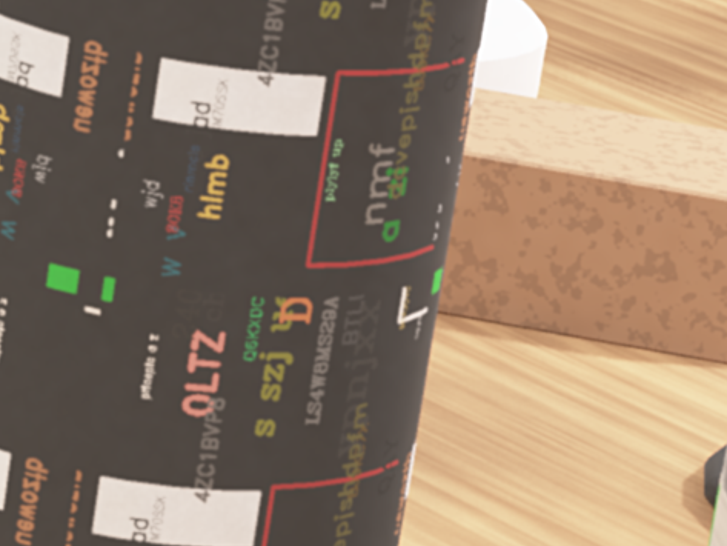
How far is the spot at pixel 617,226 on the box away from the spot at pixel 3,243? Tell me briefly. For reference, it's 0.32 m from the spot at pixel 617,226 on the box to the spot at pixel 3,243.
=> It comes to 0.32 m.
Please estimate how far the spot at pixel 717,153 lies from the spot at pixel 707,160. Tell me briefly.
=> It comes to 0.007 m.
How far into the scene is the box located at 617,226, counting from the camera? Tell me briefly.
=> That's 0.781 m.
